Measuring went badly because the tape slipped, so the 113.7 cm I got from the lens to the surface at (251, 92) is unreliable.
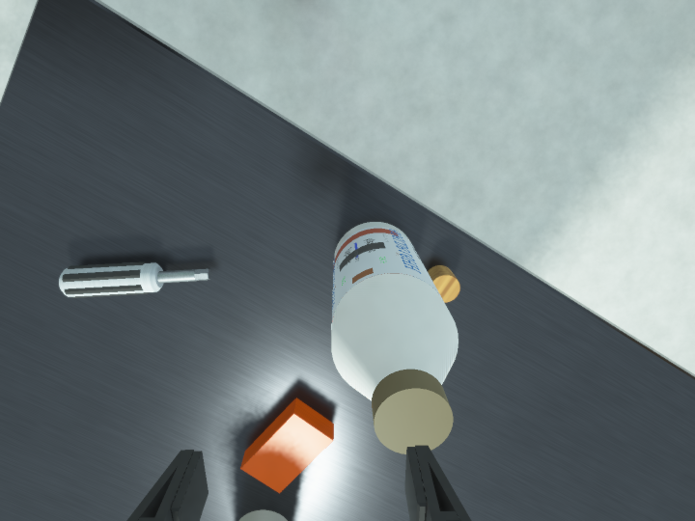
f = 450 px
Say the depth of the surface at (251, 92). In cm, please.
110.6
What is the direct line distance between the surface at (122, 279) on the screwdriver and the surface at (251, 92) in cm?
89.2
